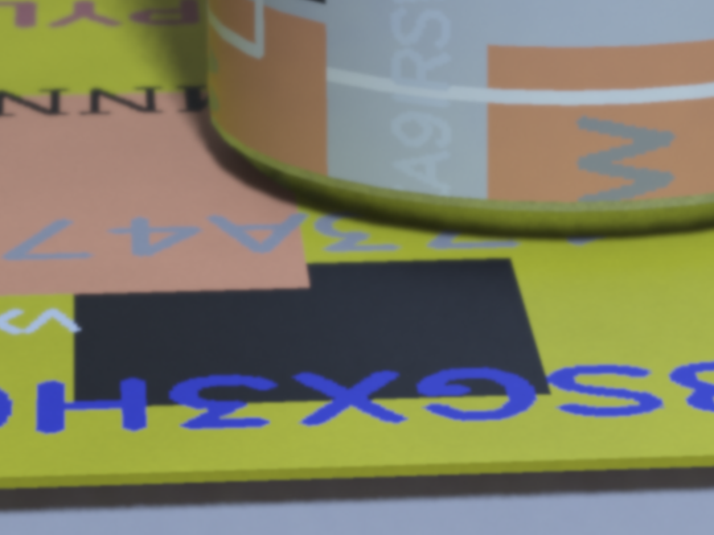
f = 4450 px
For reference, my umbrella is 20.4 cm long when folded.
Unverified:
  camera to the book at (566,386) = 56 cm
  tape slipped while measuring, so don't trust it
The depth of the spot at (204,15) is 52.2 cm.
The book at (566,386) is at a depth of 40 cm.
